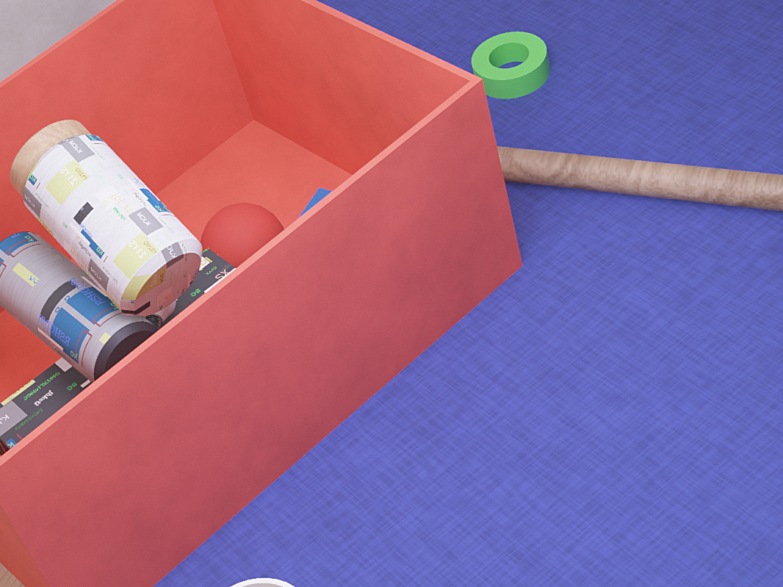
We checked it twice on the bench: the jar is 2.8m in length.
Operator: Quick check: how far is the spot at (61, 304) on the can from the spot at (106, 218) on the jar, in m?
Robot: Roughly 0.074m
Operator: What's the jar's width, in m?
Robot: Roughly 0.064m
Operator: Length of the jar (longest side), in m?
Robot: 2.8m can't be right. It looks like about 0.137m.
